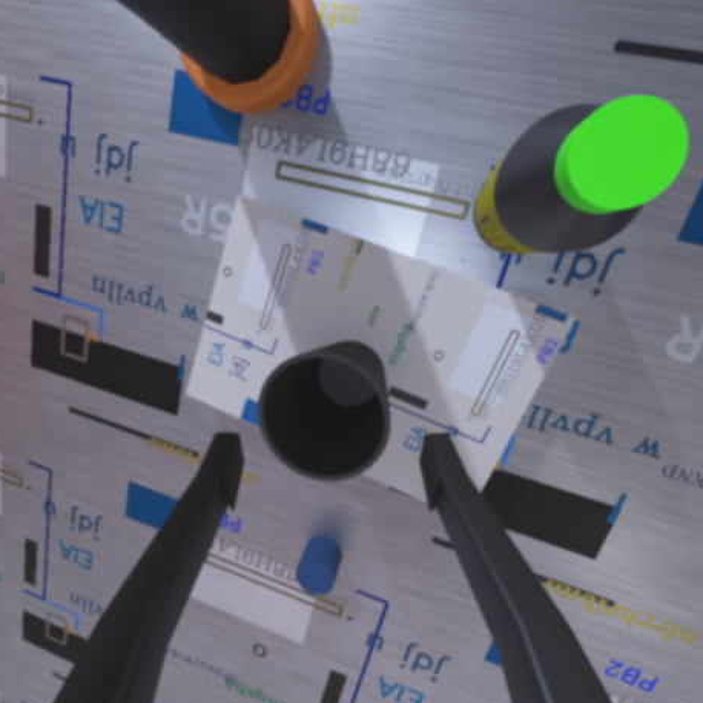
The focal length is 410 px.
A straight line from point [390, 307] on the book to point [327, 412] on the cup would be 7.7 cm long.
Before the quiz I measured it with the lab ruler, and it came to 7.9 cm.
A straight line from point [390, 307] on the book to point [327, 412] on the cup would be 7.9 cm long.
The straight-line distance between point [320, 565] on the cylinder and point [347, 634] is 10 cm.
